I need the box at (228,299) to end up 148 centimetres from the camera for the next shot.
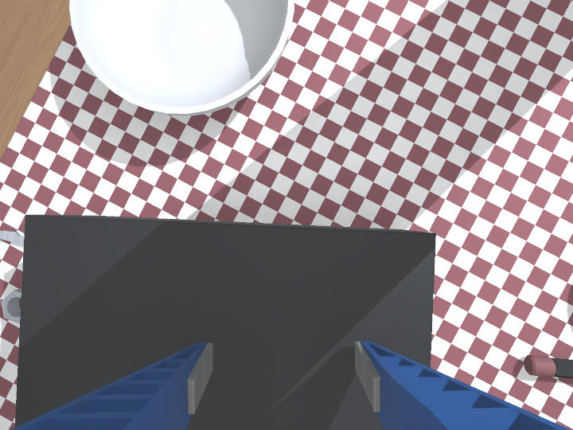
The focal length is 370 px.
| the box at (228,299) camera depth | 15 centimetres |
